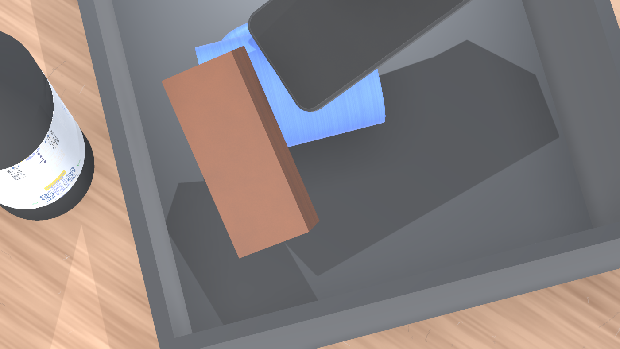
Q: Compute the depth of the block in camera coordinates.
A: The depth is 84.6 cm.
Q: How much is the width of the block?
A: 5.5 cm or so.
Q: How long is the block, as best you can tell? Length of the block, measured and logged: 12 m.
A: Roughly 12 cm. The 12 m figure must have the wrong number or unit.
